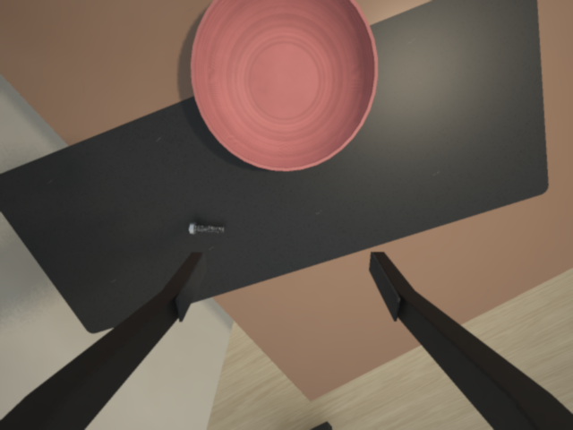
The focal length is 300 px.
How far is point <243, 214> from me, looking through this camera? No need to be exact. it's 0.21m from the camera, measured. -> 0.21m
